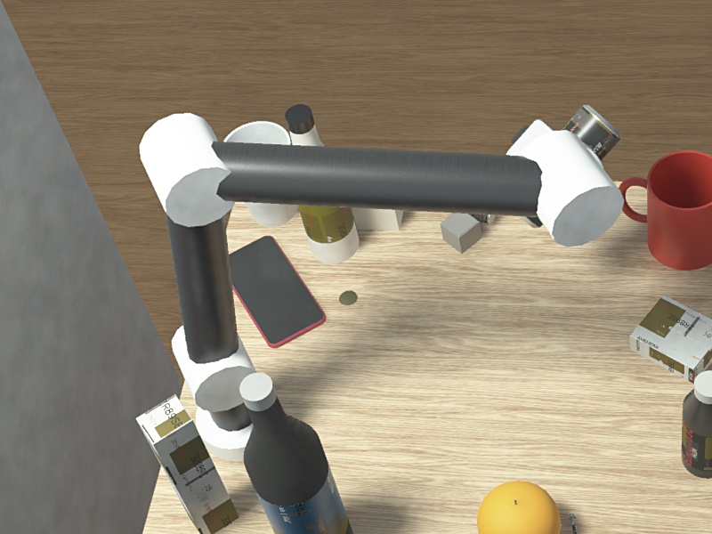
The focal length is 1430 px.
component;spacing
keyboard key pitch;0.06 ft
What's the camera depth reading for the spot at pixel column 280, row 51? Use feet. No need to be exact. 11
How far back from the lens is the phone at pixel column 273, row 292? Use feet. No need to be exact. 6
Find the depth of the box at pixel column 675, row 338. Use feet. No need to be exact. 5
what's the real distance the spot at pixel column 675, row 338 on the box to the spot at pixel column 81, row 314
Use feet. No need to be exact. 3
